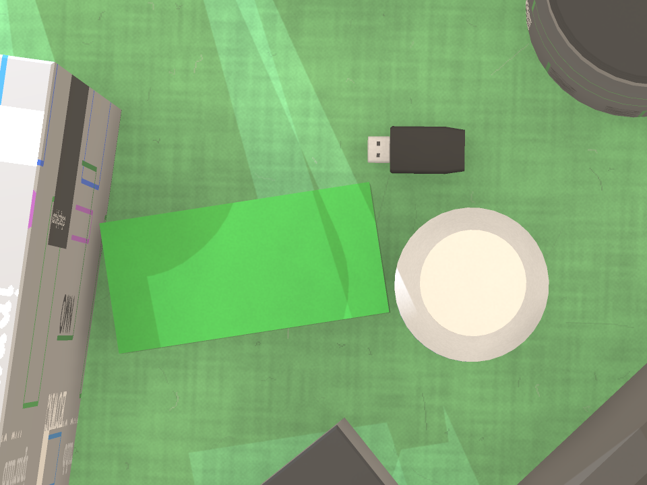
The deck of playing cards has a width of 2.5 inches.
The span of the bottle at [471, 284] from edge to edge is 1.7 inches.
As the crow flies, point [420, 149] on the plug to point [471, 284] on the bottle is 4.5 inches.
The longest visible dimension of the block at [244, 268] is 3.3 inches.
